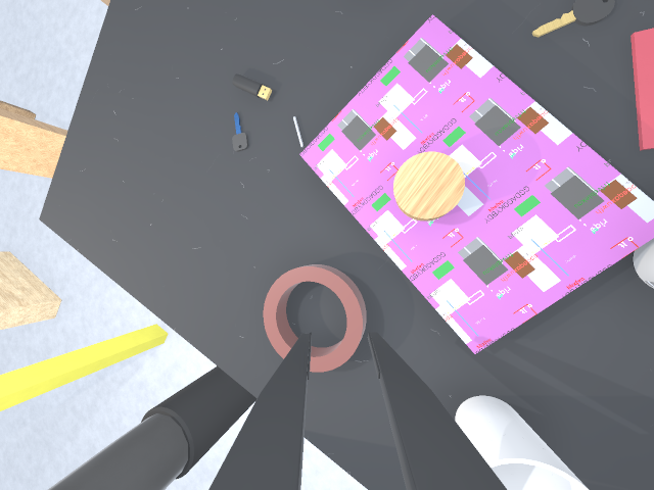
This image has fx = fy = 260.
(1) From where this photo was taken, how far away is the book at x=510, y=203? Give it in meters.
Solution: 0.21 meters.
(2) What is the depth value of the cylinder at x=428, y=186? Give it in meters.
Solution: 0.205 meters.
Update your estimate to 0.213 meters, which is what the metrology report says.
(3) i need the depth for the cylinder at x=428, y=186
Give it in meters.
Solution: 0.213 meters.
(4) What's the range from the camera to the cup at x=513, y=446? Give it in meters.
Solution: 0.173 meters.
